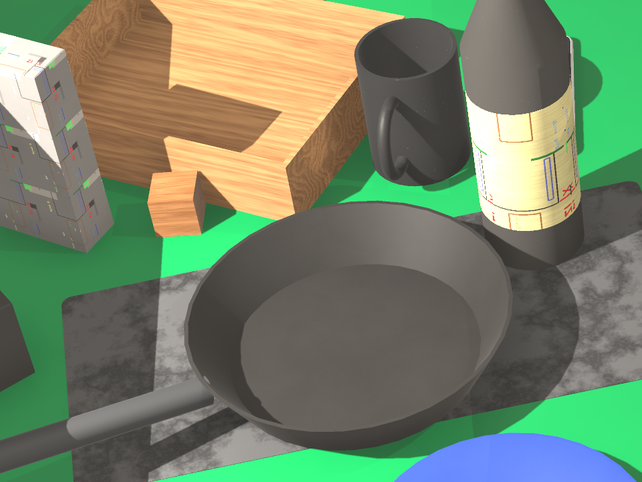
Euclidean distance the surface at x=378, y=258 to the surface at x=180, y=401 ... 0.22 m
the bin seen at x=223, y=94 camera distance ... 1.82 m
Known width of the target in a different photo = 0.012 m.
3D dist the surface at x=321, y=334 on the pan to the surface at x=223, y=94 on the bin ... 0.32 m
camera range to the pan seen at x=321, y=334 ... 1.57 m
